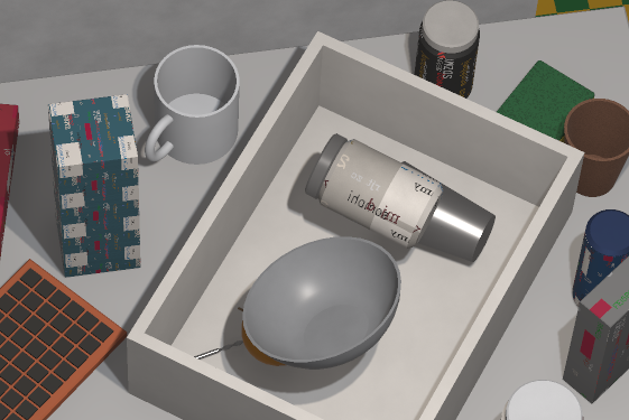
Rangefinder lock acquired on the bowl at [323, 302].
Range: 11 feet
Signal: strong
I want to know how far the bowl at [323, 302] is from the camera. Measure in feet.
11 feet
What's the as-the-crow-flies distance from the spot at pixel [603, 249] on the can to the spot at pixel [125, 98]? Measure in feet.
1.7 feet
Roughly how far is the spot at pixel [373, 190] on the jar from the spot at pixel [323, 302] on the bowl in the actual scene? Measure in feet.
0.4 feet
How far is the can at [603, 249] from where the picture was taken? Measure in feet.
10.9 feet
